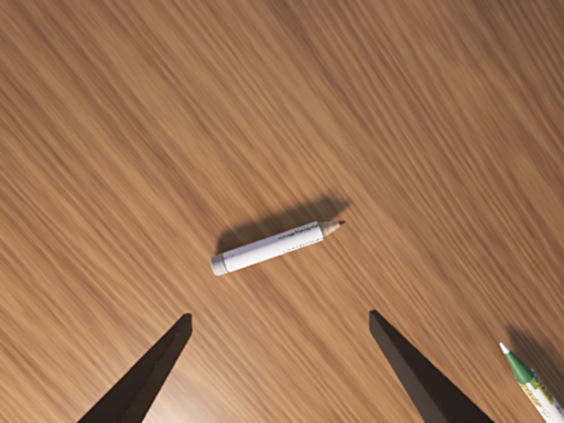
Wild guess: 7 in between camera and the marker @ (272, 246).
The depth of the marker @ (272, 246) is 8.3 in.
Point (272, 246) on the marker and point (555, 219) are 7.3 in apart.
